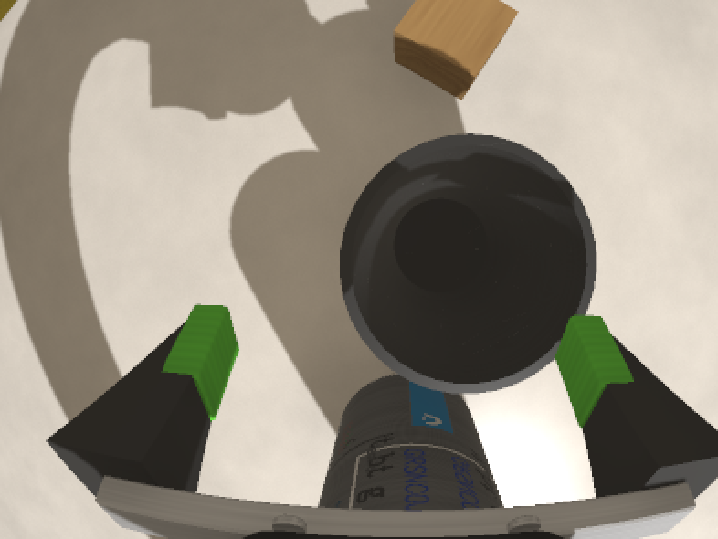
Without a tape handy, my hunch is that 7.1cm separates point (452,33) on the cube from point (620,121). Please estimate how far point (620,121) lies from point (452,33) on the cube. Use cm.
about 9.8cm

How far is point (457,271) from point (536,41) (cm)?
about 11.8cm

